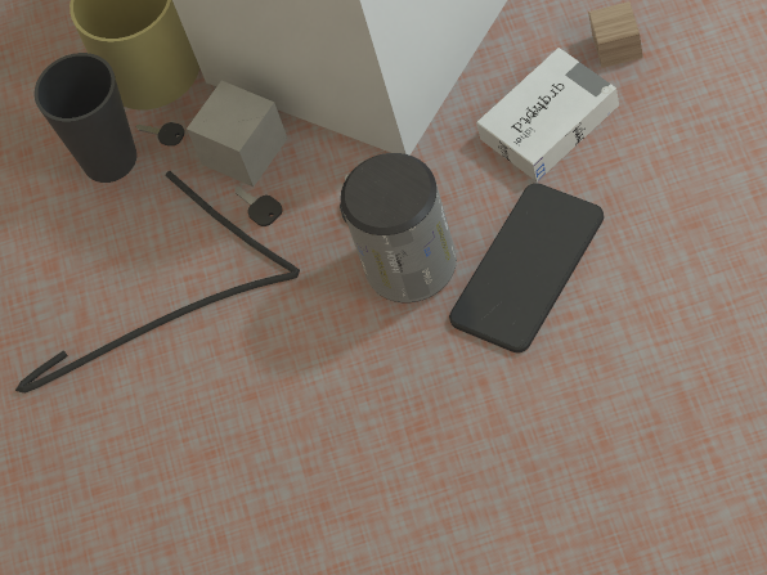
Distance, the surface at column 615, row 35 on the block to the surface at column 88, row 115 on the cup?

about 0.43 m

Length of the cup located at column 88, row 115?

about 0.12 m

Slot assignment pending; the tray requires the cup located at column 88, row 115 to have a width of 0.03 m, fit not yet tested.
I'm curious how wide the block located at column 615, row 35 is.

about 0.04 m

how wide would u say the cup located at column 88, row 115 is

about 0.06 m

